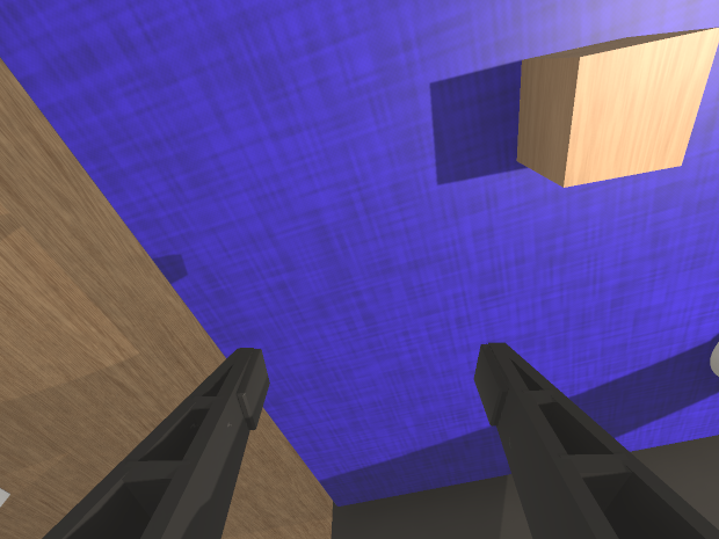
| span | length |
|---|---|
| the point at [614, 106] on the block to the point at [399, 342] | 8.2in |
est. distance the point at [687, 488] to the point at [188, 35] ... 23in
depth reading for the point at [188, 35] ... 6.9in
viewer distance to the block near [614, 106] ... 5.7in
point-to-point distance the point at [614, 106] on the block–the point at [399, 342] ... 8.2in
